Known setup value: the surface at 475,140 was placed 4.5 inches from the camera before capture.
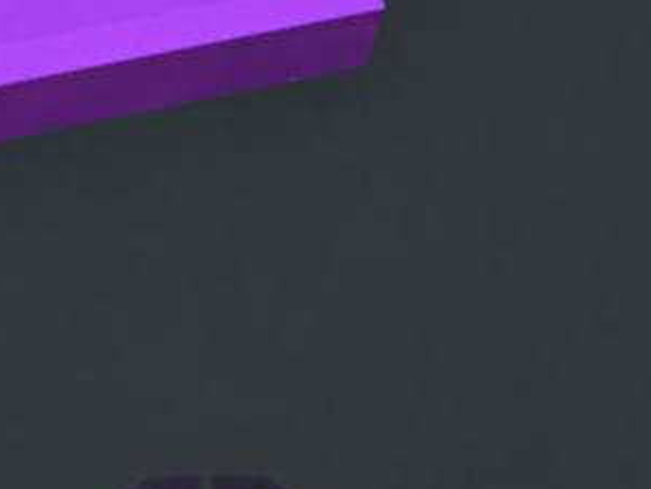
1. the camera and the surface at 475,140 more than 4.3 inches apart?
Yes
